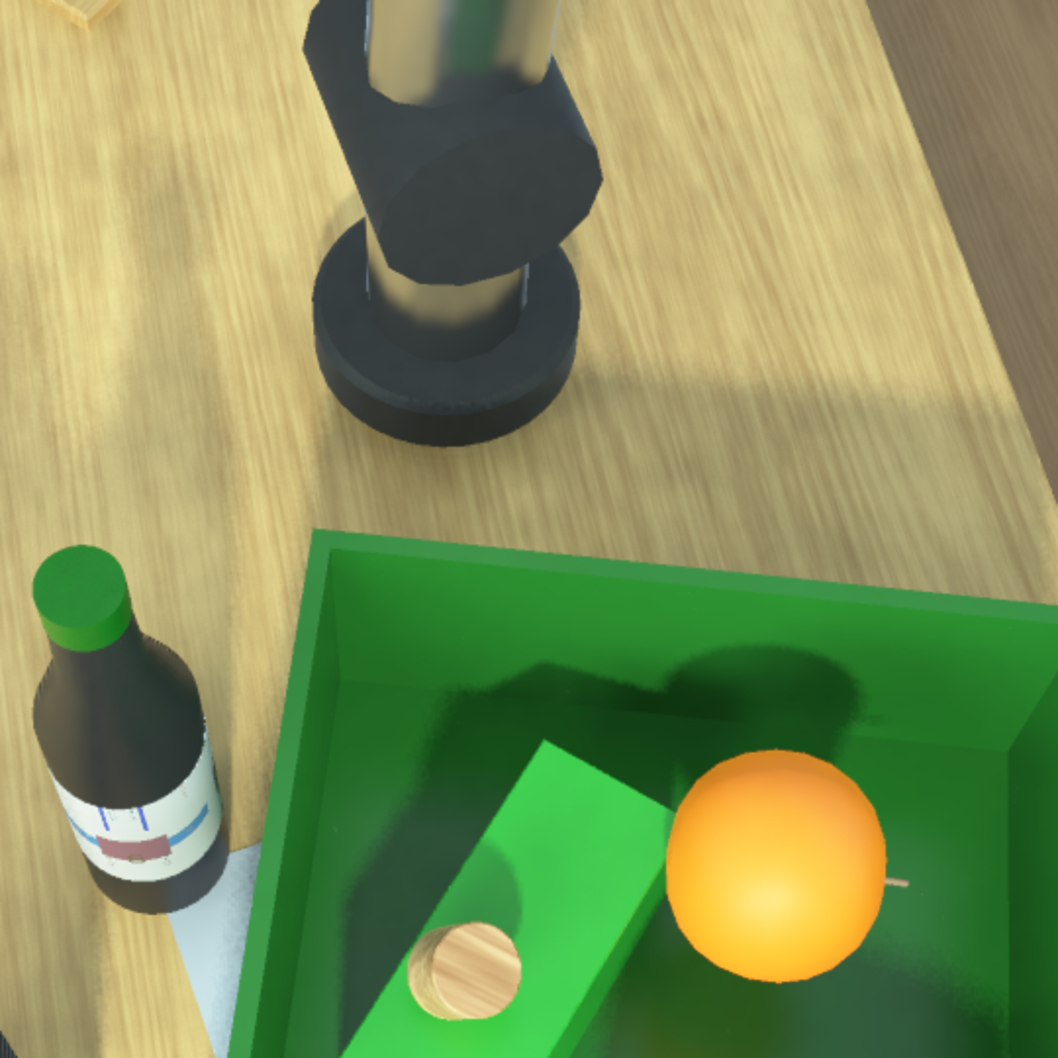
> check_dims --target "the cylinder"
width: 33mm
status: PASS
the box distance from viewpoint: 653mm
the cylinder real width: 33mm
